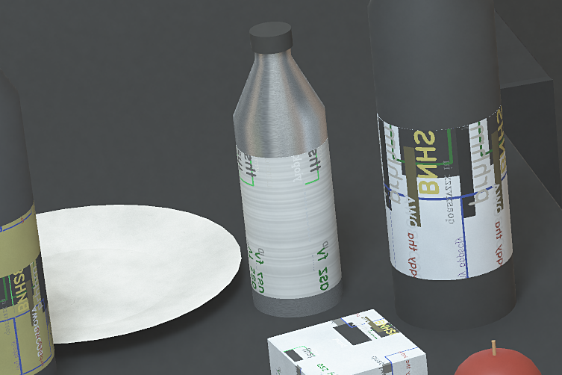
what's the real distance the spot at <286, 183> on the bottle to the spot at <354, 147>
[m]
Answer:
0.33m.
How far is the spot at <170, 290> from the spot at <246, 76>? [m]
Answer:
0.43m.
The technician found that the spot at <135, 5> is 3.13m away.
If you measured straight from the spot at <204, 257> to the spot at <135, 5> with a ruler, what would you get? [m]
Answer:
0.6m.
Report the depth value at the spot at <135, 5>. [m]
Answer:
3.13m.
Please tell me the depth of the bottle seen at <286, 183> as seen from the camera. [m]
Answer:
2.45m.
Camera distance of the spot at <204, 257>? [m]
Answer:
2.58m.
